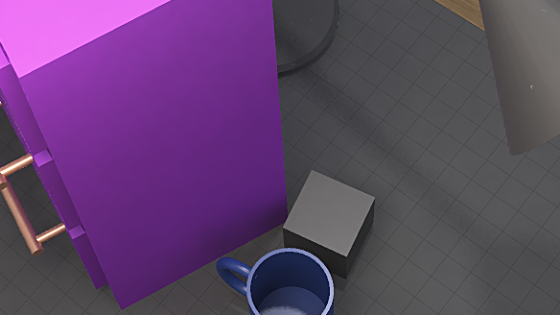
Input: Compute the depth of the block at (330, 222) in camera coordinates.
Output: About 112.7cm.
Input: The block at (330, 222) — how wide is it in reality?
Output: About 6.4cm.
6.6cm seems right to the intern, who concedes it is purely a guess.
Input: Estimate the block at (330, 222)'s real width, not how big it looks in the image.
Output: About 6.4cm.
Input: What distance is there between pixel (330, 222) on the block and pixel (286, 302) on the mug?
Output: About 8.5cm.
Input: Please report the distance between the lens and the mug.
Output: About 115.4cm.
